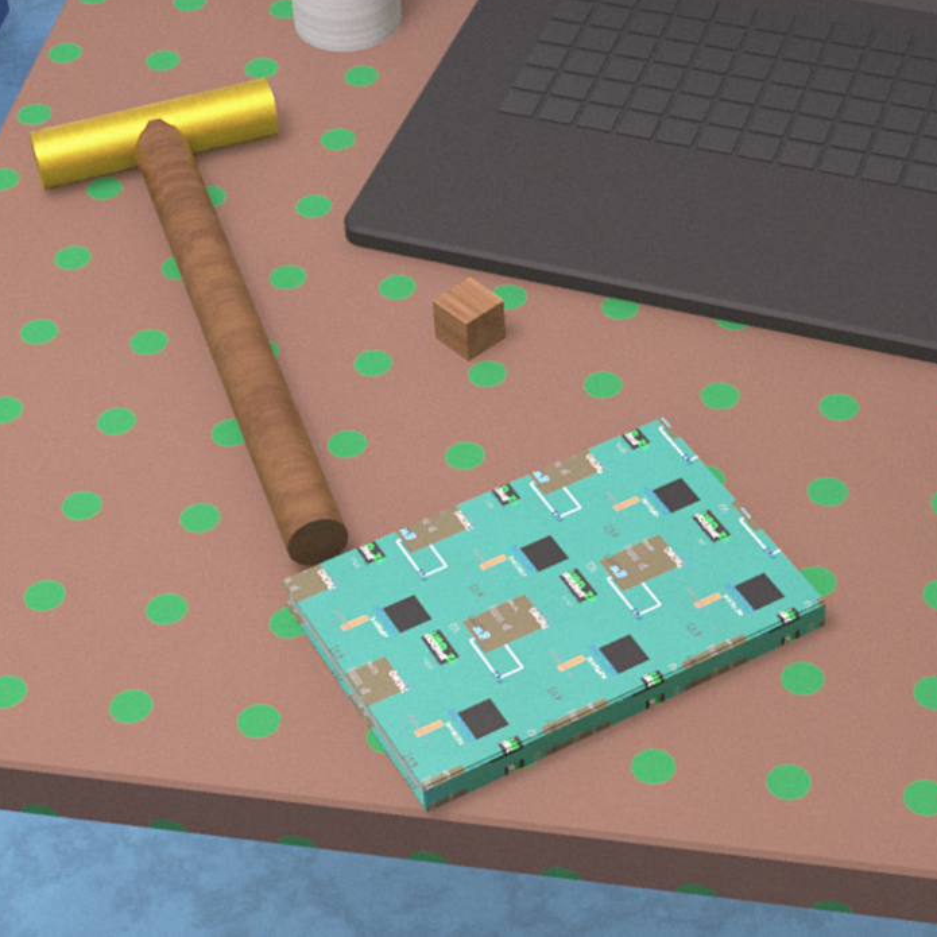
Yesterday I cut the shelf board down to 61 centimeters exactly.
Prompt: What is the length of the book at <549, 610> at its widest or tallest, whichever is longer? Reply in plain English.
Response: 17.3 centimeters or so.

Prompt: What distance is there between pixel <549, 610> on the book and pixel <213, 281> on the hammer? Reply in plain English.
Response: Estimated: 22.9 centimeters.

